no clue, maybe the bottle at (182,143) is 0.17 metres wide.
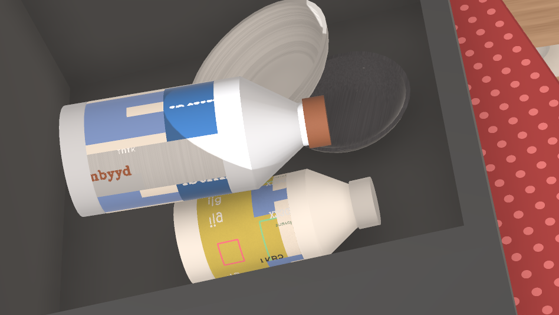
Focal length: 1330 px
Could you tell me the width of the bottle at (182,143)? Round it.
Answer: 0.07 metres
